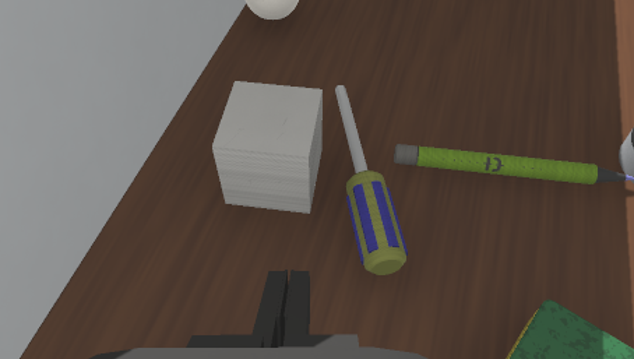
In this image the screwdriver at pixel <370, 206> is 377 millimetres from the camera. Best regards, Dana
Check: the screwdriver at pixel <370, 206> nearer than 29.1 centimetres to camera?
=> No.
